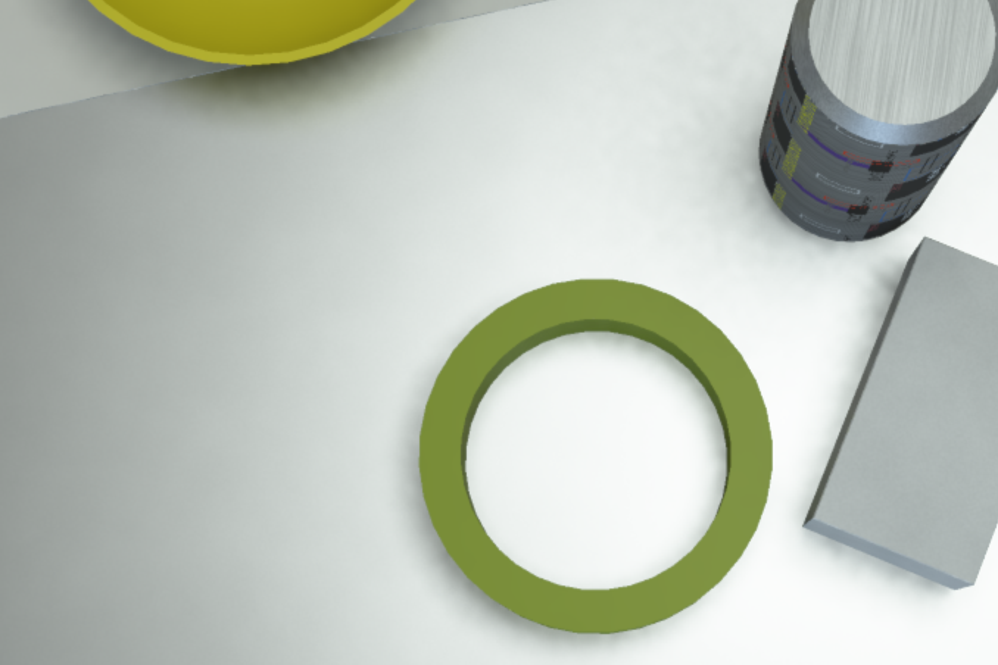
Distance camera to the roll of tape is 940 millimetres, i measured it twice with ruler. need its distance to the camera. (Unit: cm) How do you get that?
Depth = 94.0 cm, as given
There's nothing to calculate: the depth is 94.0 cm.
